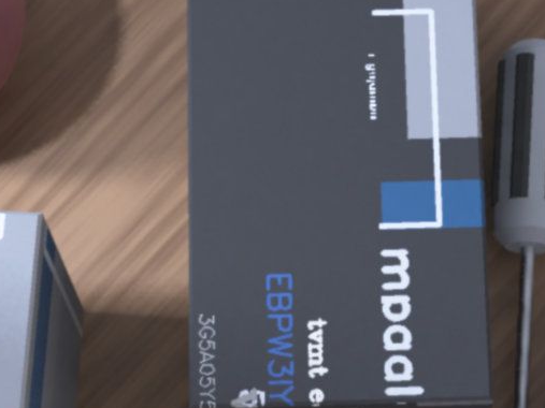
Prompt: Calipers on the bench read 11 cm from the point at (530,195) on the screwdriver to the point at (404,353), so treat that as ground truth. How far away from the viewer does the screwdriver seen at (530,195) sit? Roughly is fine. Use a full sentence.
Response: The camera is separated from the screwdriver seen at (530,195) by 77 cm.

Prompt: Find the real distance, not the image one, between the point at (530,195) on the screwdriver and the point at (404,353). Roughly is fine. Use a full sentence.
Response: The vector from the point at (530,195) on the screwdriver to the point at (404,353) has a length of 11 cm.

